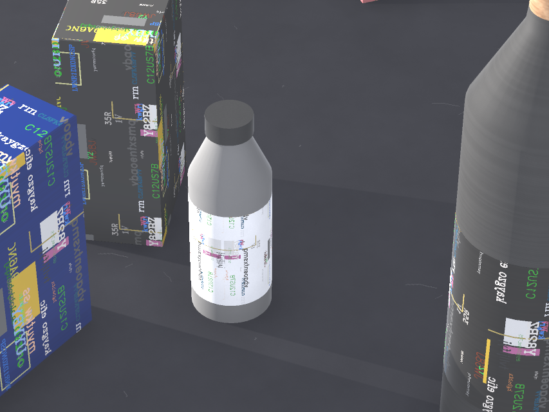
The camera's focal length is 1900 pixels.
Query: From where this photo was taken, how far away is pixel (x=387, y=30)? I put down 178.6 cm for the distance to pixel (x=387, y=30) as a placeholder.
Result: Around 149.3 cm.
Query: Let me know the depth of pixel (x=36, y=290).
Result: Around 116 cm.
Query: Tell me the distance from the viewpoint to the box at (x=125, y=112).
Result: Around 121.8 cm.
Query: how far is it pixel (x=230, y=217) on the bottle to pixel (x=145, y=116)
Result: Around 9.7 cm.
